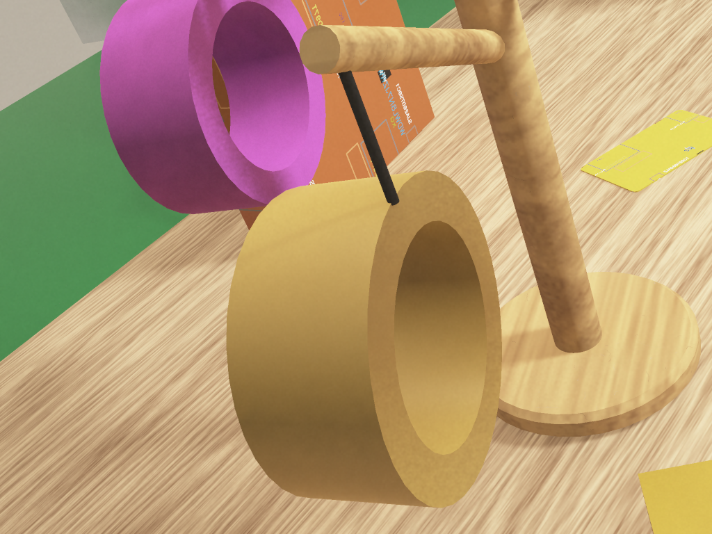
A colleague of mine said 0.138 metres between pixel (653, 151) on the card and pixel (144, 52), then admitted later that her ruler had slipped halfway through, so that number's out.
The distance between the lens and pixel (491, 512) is 0.372 metres.
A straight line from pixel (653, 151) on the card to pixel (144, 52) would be 0.34 metres long.
